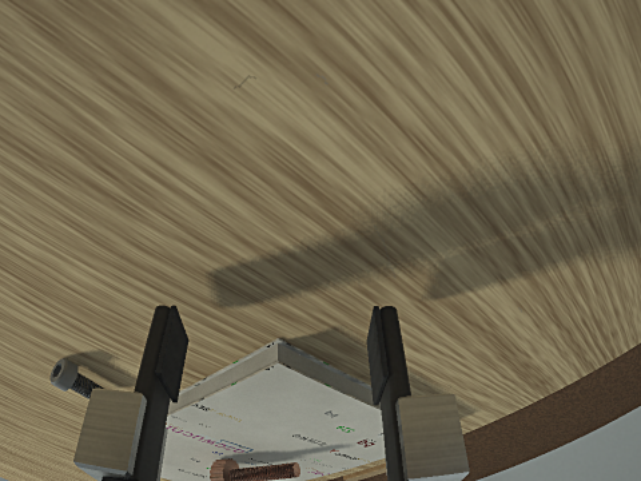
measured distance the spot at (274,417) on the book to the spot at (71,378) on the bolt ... 0.103 m
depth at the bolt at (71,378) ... 0.17 m
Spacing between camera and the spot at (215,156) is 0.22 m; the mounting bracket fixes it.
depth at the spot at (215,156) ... 0.22 m
